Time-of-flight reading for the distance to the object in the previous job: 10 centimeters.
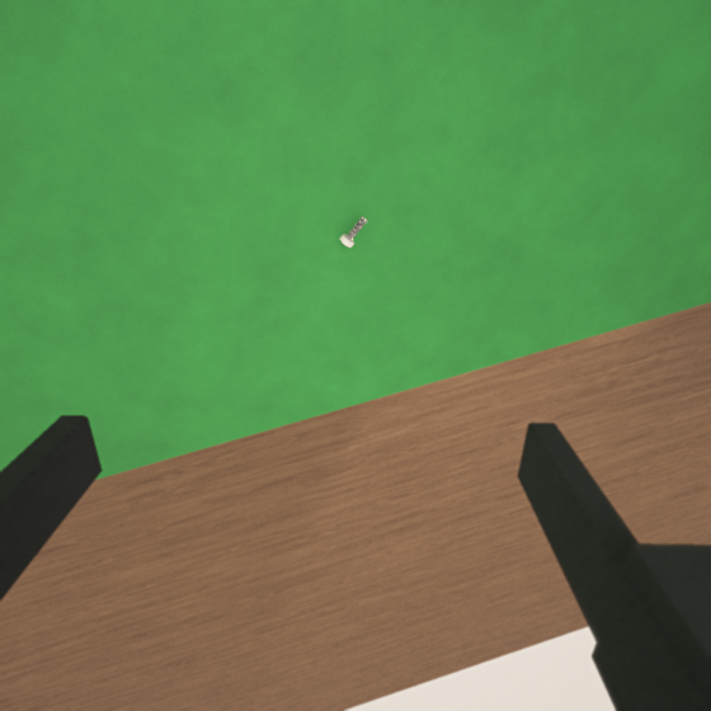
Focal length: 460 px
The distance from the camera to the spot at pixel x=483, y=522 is 210 centimeters.
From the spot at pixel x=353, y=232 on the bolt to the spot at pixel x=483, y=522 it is 207 centimeters.
